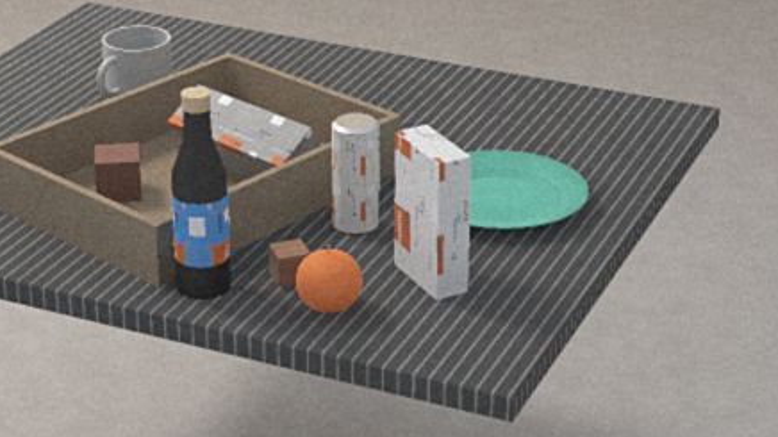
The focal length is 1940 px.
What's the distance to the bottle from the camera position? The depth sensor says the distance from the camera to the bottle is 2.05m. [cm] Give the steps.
Distance: about 205.0 cm (as stated)
No estimate is needed, so the answer is 205.0 cm.
